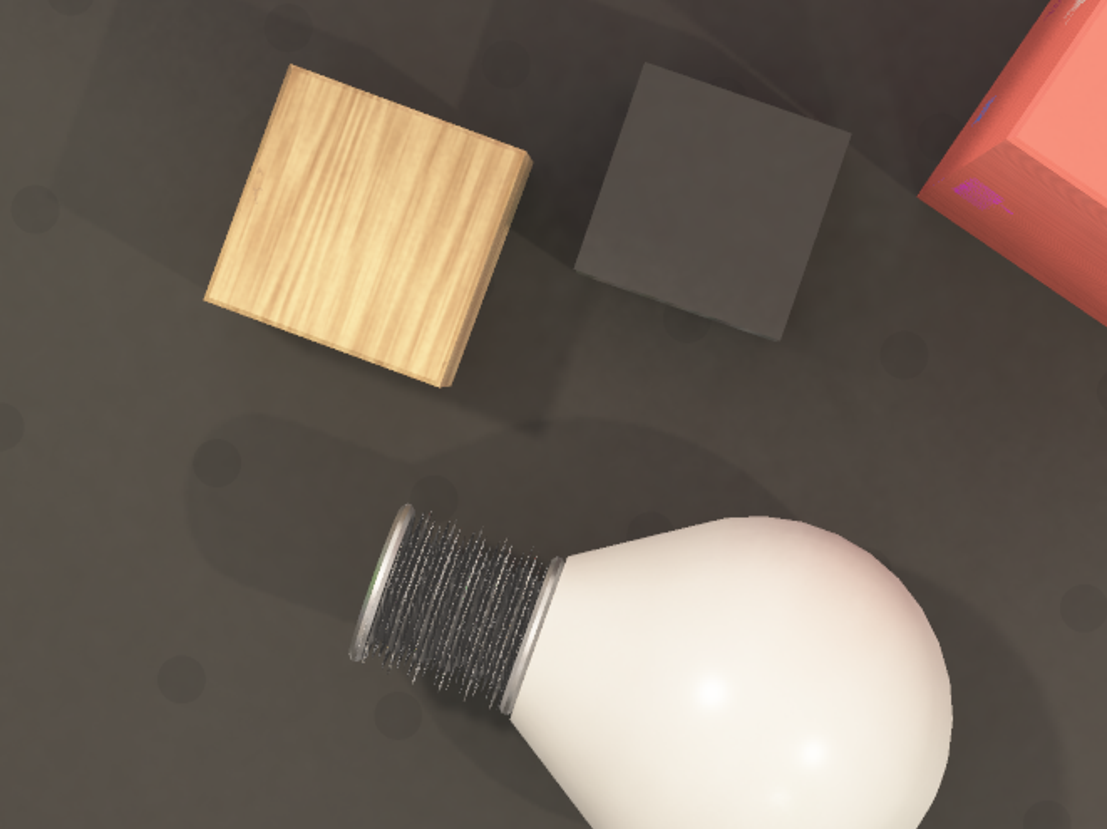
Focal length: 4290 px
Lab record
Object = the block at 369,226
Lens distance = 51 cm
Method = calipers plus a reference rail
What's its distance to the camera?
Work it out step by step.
Depth ≈ 51.0 cm (given)
So the depth is 51.0 cm.
